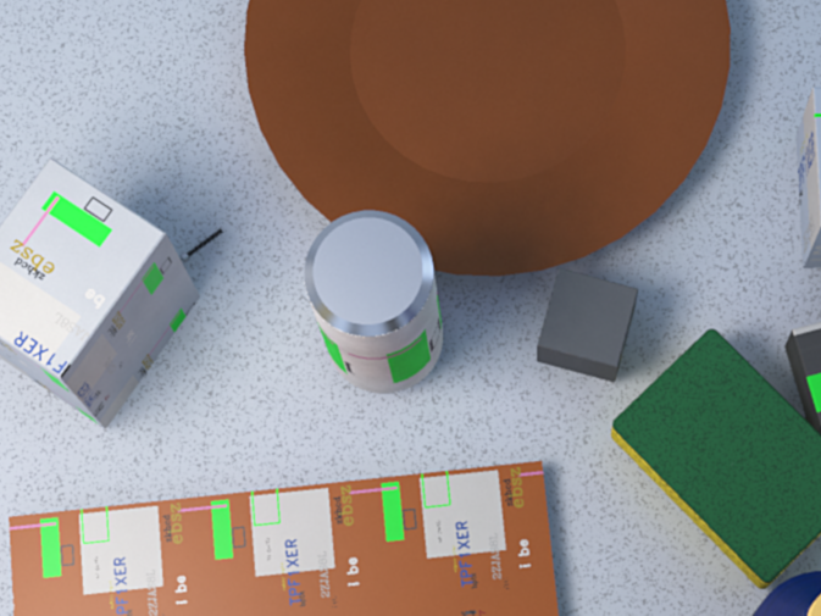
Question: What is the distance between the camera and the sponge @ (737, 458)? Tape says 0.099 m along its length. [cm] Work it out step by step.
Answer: True size = 9.9 cm (as stated)
Endpoints: (656, 378), (816, 538)
Size in pixels = sqrt((816 - 656)^2 + (538 - 378)^2) = 226 px
Focal length ≈ 2660 px
Depth = focal length * true size / size in pixels = 2660 * 9.9 / 226 = 116.5 cm
